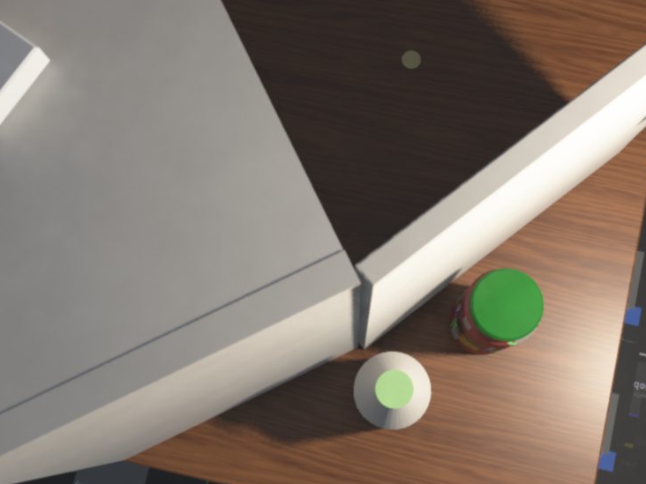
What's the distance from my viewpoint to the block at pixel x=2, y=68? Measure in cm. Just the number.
46.1

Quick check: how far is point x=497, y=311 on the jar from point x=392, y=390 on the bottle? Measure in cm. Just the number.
10.4

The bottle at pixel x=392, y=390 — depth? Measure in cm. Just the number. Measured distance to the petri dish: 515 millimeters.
75.5

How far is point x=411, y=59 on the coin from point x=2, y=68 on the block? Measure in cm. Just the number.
56.4

